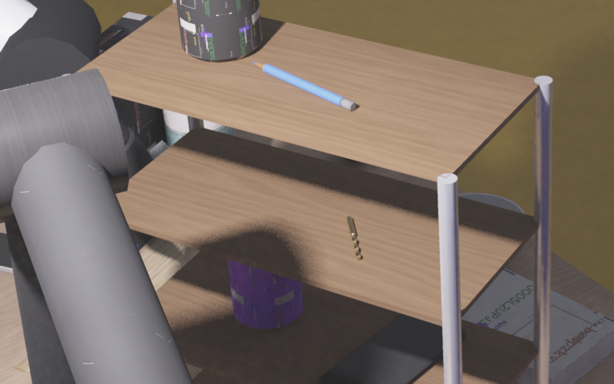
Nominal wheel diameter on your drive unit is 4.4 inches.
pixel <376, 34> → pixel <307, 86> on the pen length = 108.1 inches
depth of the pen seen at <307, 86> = 60.9 inches
